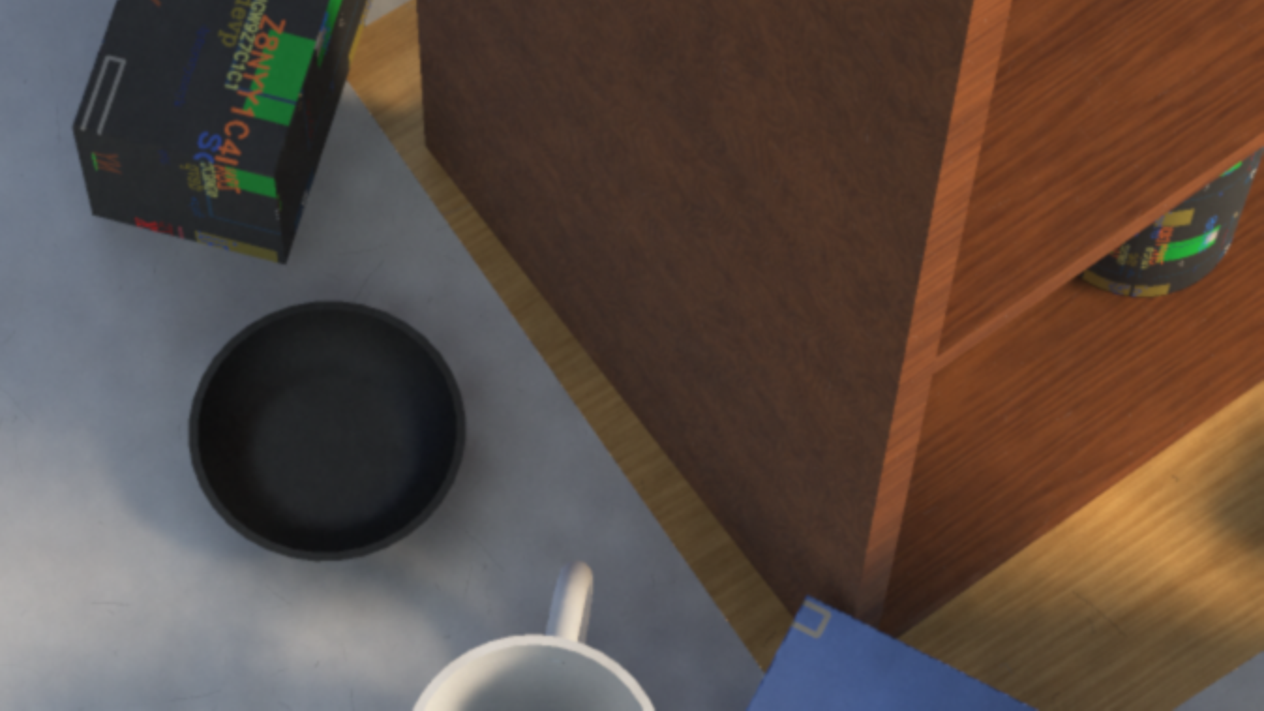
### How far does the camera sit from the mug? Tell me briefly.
The camera is 1.37 m from the mug.

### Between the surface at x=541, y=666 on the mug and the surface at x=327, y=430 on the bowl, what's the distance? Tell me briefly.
My estimate is 0.14 m.

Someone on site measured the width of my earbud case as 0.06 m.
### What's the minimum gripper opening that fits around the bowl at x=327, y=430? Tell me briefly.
About 0.09 m.

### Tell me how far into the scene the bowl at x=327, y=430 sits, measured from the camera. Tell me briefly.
The bowl at x=327, y=430 sits about 1.47 m away.

